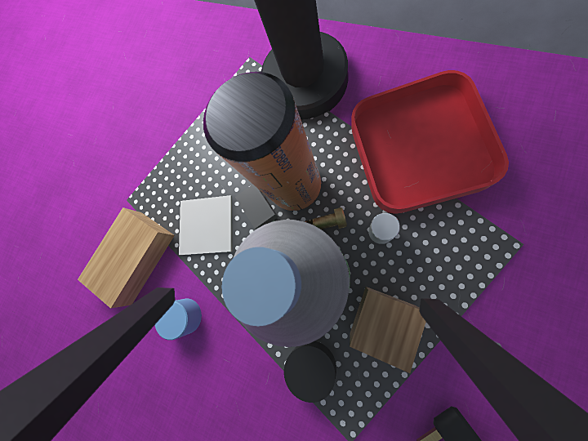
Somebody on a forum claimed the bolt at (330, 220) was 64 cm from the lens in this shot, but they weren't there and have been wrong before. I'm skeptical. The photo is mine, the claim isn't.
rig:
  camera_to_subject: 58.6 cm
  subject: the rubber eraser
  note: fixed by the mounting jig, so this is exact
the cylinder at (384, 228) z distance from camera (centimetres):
21.8
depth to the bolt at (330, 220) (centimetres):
24.5
